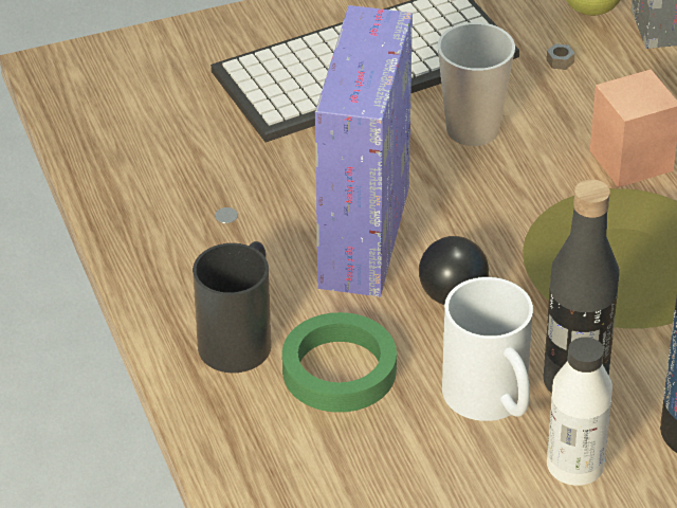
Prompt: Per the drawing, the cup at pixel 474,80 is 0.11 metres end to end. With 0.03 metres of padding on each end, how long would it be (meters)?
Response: 0.17 metres

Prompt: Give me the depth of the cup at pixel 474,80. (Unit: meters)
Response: 2.11 metres

